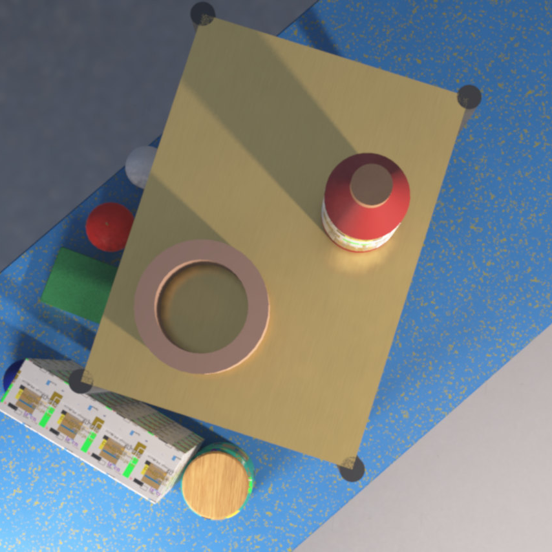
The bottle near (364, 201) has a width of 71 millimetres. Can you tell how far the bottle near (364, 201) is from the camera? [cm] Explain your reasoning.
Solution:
Actual span ~ 7.1 cm (as stated)
Edge pixels: (323, 196), (407, 210)
Span in the image = sqrt((407 - 323)**2 + (210 - 196)**2) = 85 px
Focal length ~ 1270 px
Distance = focal length * actual span / span in the image = 1270 * 7.1 / 85 = 106.1 cm
